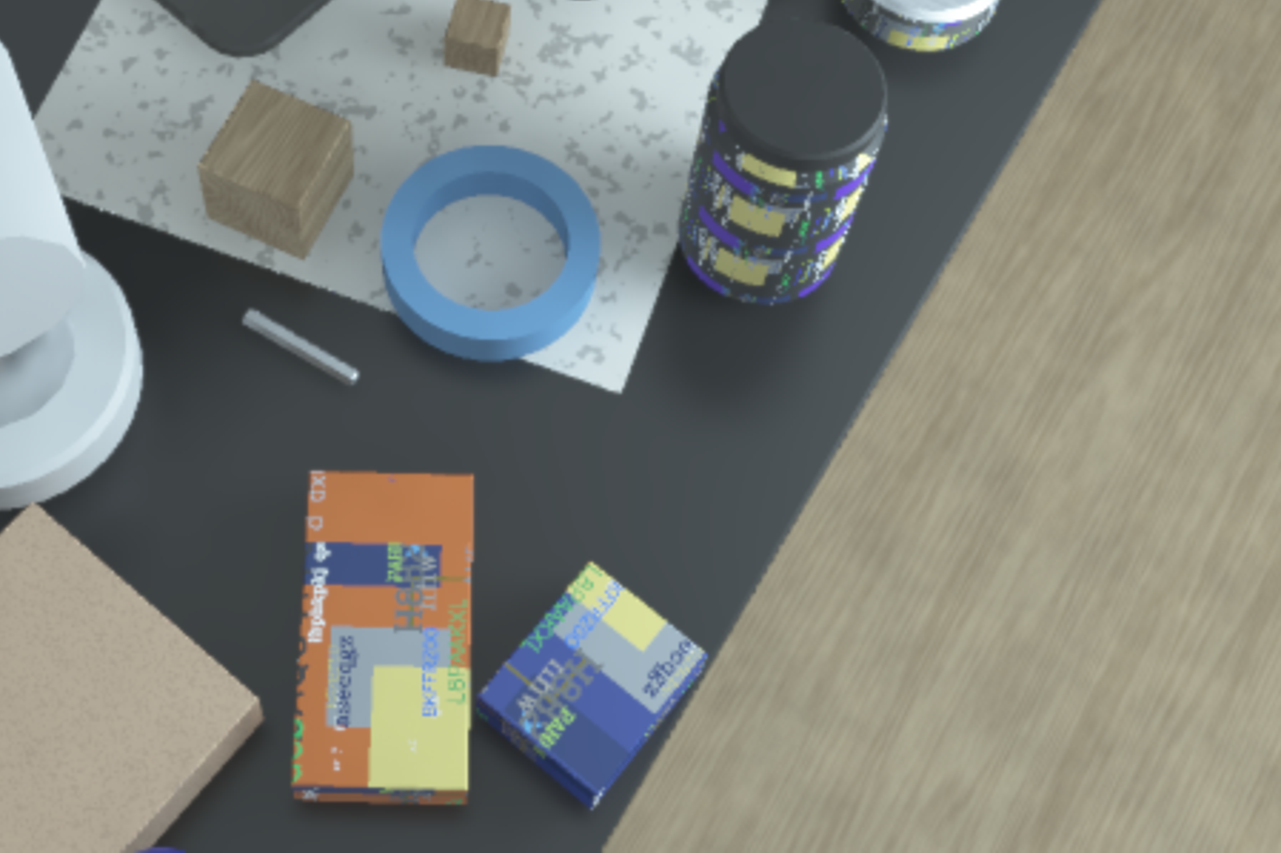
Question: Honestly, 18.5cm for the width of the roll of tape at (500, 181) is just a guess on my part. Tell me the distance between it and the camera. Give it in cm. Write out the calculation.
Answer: True size ≈ 10.3 cm
Edges: (383, 252), (597, 252)
Apparent size = 597 - 383 = 214 px
Focal length ≈ 2040 px
Depth = focal length · true size / apparent size = 2040 · 10.3 / 214 = 98.2 cm
